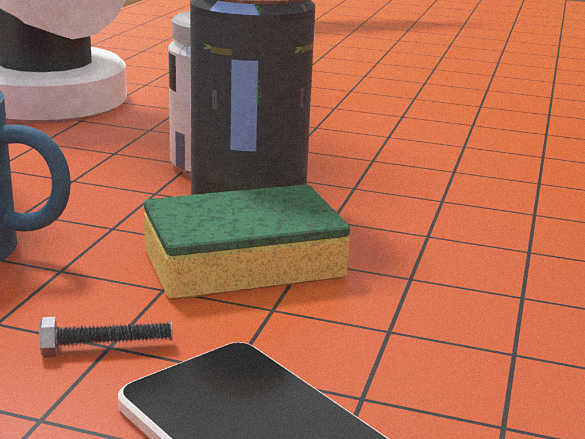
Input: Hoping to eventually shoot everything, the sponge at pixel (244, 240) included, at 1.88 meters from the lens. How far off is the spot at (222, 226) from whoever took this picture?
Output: Roughly 0.47 meters
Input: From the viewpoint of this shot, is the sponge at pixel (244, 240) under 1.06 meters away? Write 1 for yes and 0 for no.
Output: 1
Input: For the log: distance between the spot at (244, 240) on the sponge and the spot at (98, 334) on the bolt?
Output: Roughly 0.09 meters
